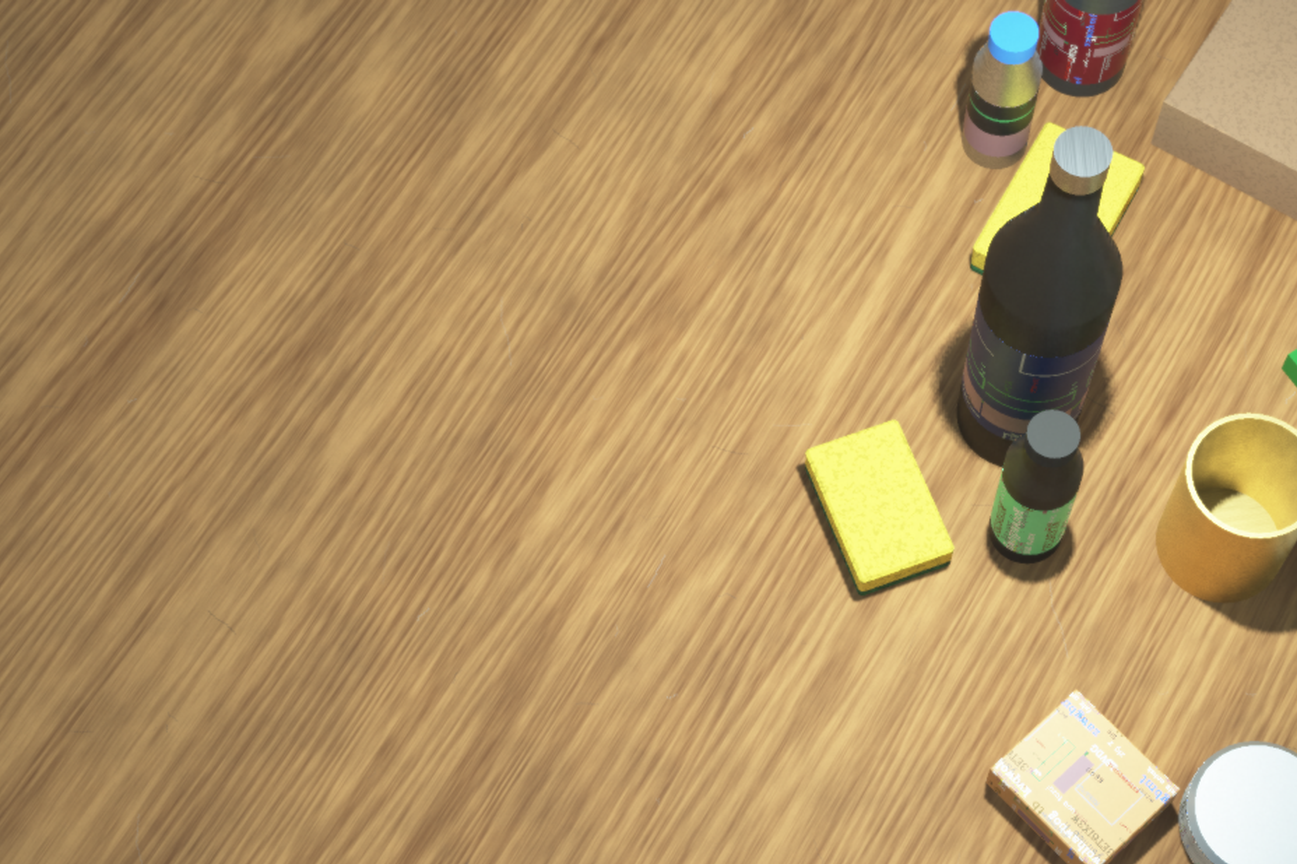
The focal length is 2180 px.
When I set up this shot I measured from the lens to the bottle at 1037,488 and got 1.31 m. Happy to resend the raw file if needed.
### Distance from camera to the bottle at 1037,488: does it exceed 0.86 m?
yes

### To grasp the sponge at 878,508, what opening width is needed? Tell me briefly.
0.07 m

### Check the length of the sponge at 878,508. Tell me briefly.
0.1 m.

